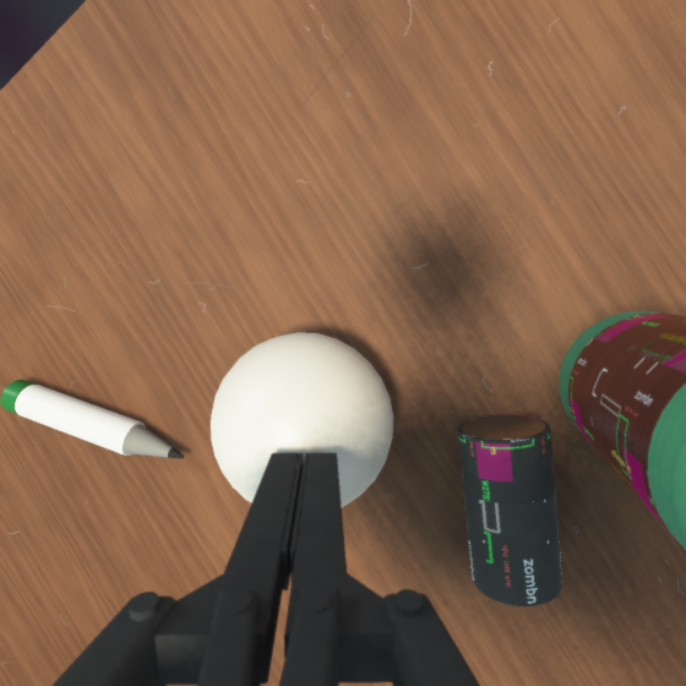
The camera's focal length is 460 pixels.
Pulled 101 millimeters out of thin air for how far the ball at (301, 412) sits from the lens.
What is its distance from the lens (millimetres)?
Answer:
The z-distance from the camera to the ball at (301, 412) is 140 millimeters.
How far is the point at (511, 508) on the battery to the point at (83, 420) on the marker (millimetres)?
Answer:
Between the point at (511, 508) on the battery and the point at (83, 420) on the marker, the distance is 190 millimeters.
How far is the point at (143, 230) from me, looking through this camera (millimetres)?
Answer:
The range from the camera to the point at (143, 230) is 214 millimeters.
